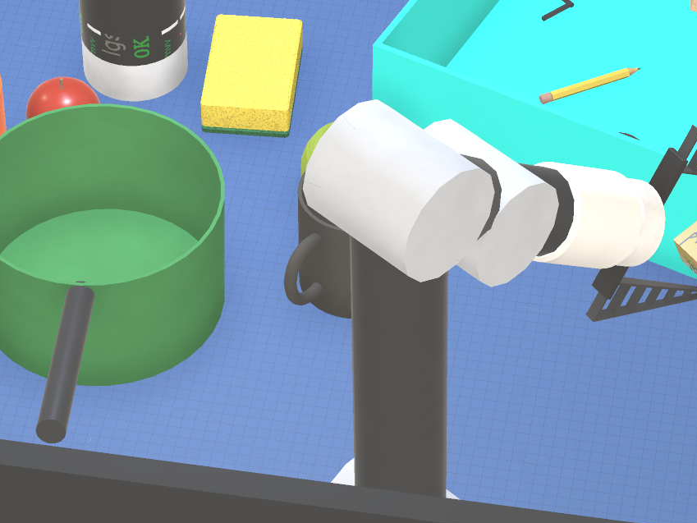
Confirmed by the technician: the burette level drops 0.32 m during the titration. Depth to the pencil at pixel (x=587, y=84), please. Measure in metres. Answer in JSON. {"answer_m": 3.05}
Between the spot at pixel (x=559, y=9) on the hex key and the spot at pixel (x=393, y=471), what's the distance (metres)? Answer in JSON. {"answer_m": 0.81}
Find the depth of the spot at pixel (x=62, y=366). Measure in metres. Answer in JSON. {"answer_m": 2.66}
